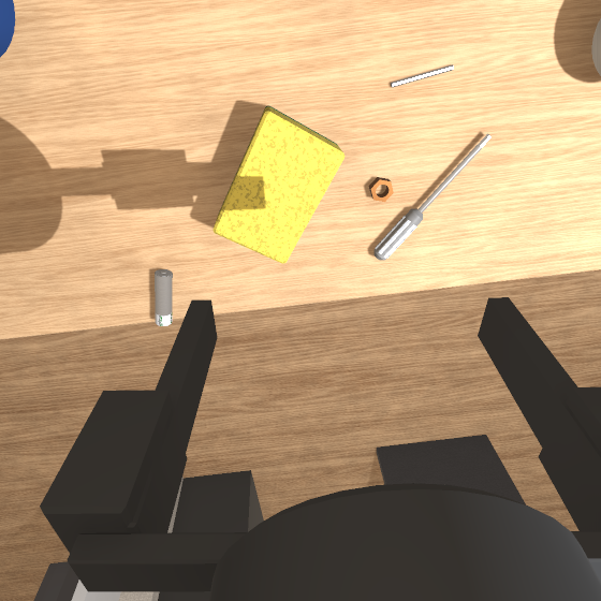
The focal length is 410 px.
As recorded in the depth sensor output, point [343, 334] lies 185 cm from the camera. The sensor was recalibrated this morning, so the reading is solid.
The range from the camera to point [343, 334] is 185 cm.
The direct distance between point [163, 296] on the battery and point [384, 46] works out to 32 cm.
